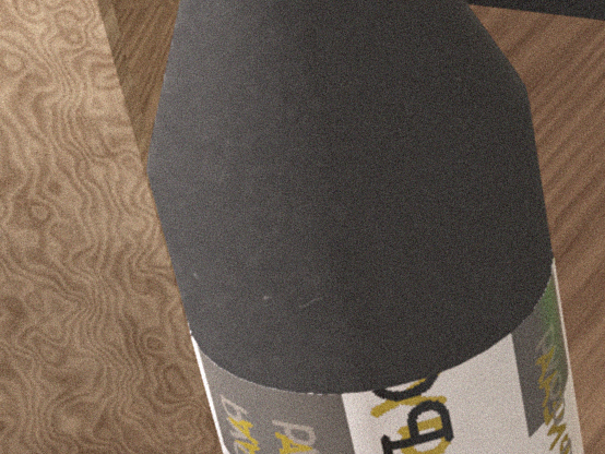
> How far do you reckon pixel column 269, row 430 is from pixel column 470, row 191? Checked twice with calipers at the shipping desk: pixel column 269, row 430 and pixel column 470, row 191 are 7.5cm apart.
7.5cm
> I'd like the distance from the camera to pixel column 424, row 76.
43.4cm
